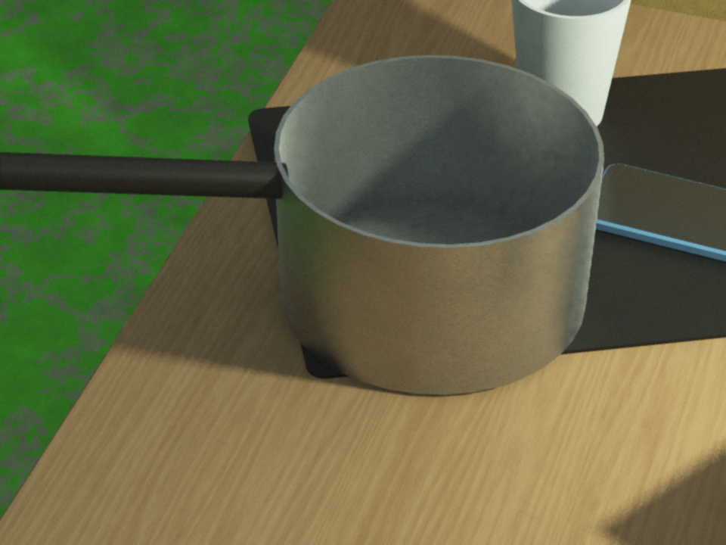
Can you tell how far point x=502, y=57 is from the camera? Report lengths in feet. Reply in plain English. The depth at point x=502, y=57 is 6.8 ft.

The stated value is 6.8 ft.

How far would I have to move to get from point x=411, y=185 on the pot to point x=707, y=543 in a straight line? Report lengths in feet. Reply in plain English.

I get 1.4 ft.

